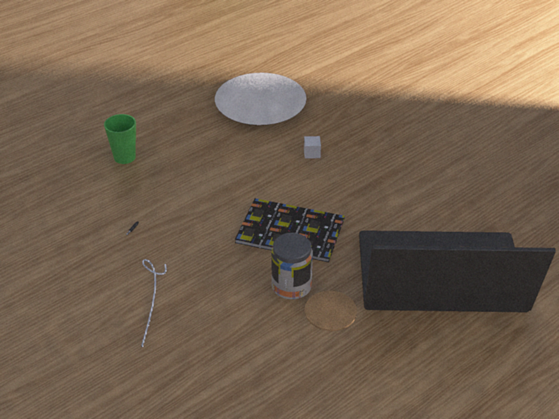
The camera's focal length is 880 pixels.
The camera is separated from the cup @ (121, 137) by 6.4 ft.
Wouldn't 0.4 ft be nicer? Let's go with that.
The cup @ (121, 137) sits 6.4 ft from the camera.
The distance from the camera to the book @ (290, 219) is 6.1 ft.
